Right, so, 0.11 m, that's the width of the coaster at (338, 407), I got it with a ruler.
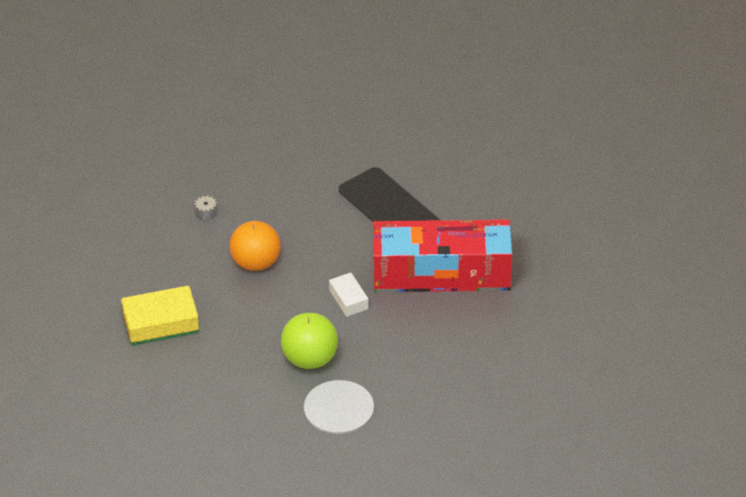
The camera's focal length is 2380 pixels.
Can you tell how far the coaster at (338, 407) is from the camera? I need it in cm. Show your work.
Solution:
True size ≈ 11.0 cm, as given
Edge pixels: (304, 407), (373, 407)
Apparent size = 373 - 304 = 69 px
Distance from the camera = focal length · true size / apparent size = 2380 · 11.0 / 69 = 379.4 cm
